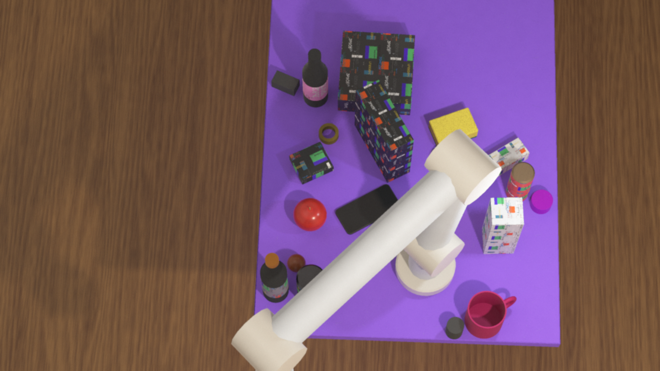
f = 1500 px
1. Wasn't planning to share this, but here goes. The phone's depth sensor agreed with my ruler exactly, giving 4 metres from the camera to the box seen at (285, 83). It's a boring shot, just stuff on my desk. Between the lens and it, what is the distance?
4 metres
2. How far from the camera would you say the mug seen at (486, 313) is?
approximately 3.81 metres
